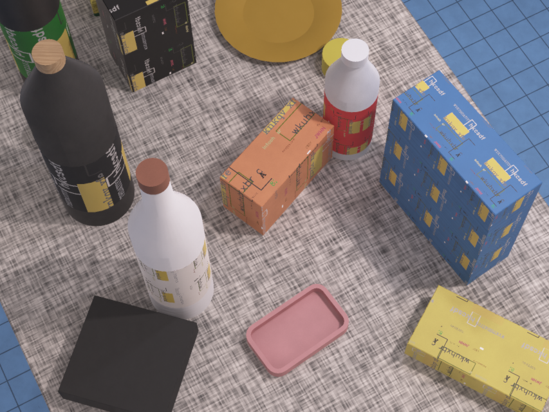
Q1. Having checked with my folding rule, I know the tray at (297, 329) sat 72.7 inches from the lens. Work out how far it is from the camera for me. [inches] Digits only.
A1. 72.7

